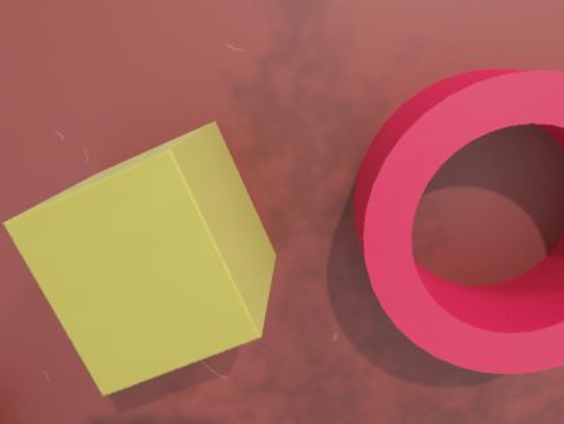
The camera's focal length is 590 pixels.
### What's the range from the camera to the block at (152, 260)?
Roughly 18 centimetres from the viewpoint.

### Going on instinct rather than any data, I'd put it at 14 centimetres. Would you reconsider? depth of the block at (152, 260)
Estimated at 18 centimetres.

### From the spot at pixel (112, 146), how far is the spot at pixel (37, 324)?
Roughly 9 centimetres in a straight line.

